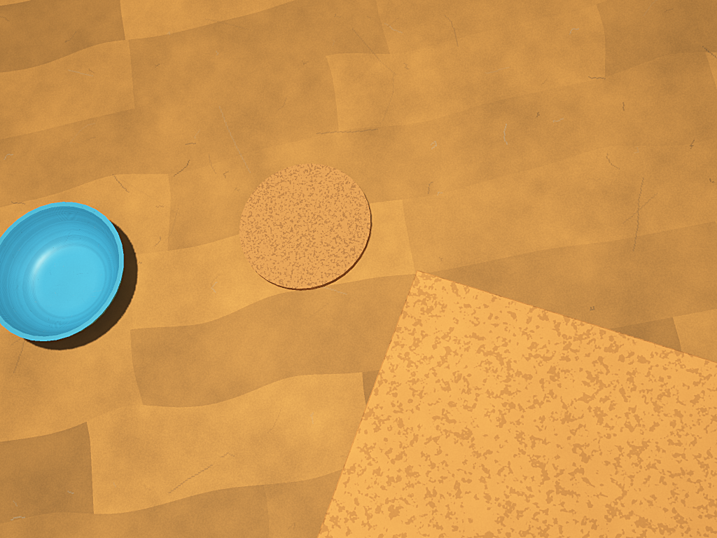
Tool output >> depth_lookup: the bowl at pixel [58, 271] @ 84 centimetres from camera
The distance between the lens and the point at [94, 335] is 82 centimetres.
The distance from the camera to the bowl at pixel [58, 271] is 84 centimetres.
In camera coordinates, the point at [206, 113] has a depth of 87 centimetres.
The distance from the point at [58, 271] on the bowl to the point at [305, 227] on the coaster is 22 centimetres.
